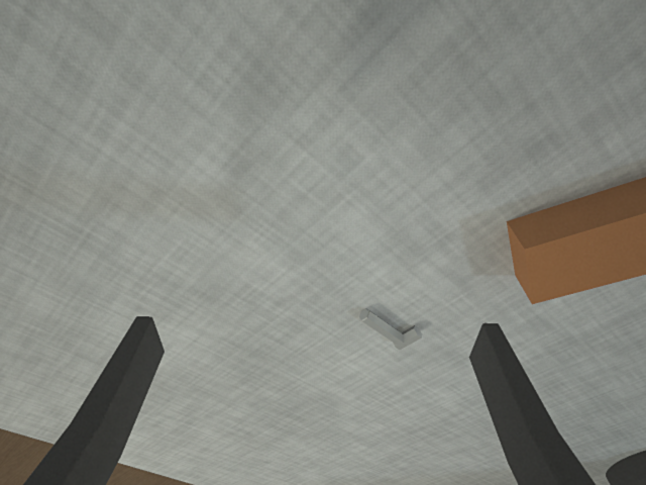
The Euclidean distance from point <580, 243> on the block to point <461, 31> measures 9 centimetres.
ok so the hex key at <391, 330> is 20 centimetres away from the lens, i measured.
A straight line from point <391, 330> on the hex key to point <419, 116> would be 11 centimetres long.
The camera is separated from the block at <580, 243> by 15 centimetres.
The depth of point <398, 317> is 20 centimetres.
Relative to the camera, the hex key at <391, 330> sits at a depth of 20 centimetres.
